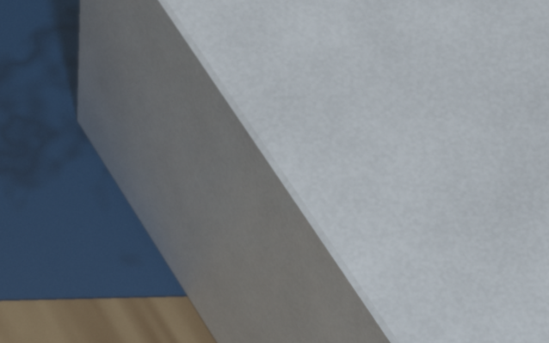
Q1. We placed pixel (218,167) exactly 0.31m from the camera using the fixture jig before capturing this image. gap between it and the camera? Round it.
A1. 0.31m.

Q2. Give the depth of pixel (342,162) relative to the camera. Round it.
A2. 0.29m.

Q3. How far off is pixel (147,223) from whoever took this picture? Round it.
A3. 0.36m.

